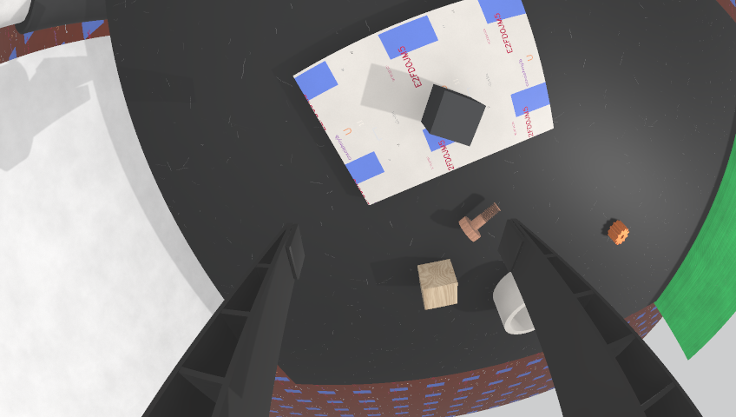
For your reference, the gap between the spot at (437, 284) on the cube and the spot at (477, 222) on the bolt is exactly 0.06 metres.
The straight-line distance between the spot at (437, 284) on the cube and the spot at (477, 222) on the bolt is 0.06 metres.
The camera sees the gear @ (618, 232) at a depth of 0.21 metres.
